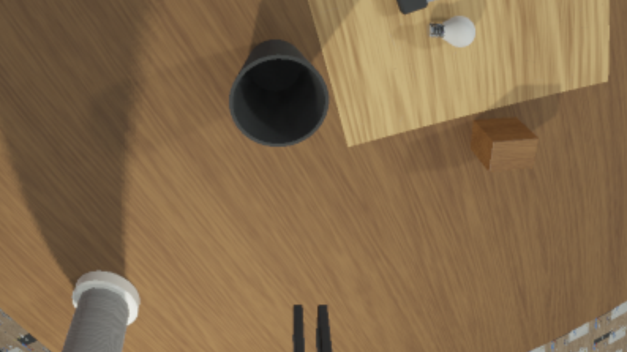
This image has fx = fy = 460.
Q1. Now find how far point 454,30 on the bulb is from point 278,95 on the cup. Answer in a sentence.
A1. As the crow flies, point 278,95 on the cup to point 454,30 on the bulb is 6.8 inches.

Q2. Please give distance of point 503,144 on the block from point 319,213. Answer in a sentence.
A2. A straight line from point 503,144 on the block to point 319,213 would be 8.4 inches long.

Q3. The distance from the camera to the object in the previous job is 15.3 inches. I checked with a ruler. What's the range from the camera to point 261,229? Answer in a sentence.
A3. The depth of point 261,229 is 20.5 inches.

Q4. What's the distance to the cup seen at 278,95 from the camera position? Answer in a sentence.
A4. Relative to the camera, the cup seen at 278,95 sits at a depth of 16.8 inches.

